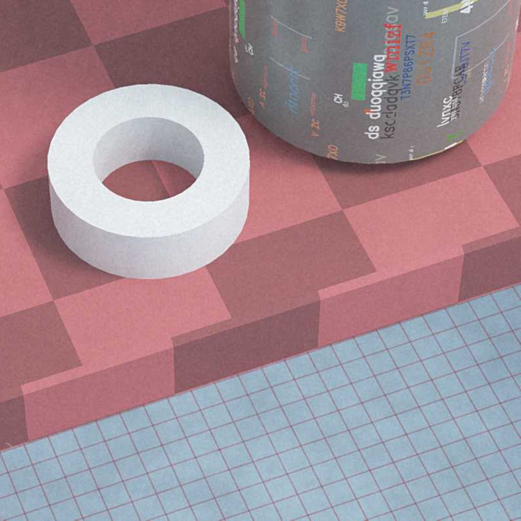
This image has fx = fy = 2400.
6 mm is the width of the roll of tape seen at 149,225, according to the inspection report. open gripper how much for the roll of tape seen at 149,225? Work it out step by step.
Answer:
6 mm can't be right, so I'll go by the picture.
Depth: about 68.1 cm
Edge pixels: (49, 181), (248, 181)
Apparent size = 248 - 49 = 199 px
True size = depth * apparent size / focal length = 68.1 * 199 / 2400 = 5.6 cm
